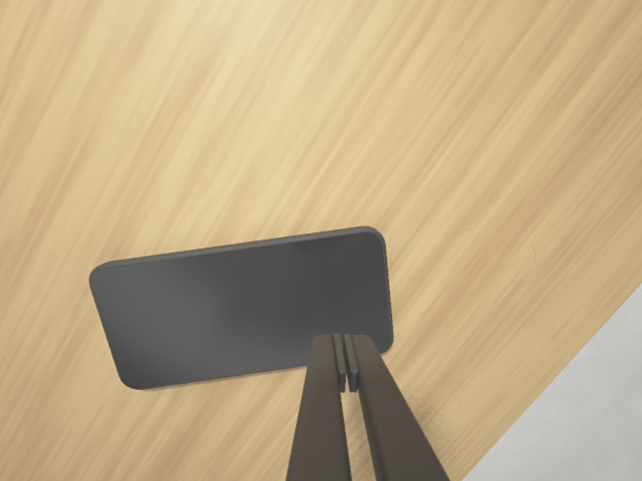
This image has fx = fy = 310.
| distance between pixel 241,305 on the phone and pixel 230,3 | 13.7 cm |
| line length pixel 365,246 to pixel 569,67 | 12.8 cm |
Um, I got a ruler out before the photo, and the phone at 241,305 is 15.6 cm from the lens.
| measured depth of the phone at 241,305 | 15.6 cm |
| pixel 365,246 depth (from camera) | 15.2 cm |
